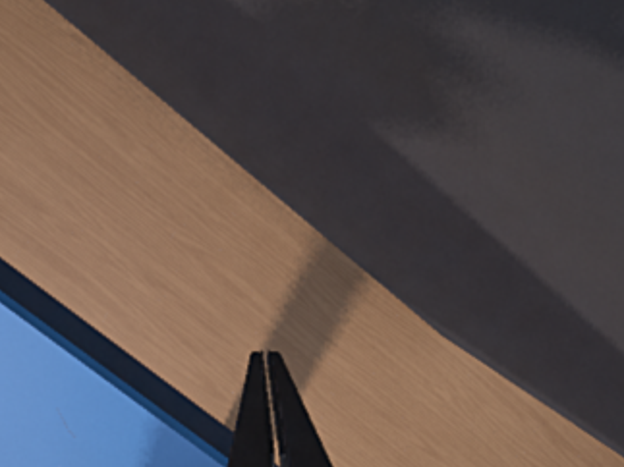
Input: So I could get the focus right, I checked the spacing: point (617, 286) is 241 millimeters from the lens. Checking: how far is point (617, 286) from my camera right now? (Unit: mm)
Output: 241
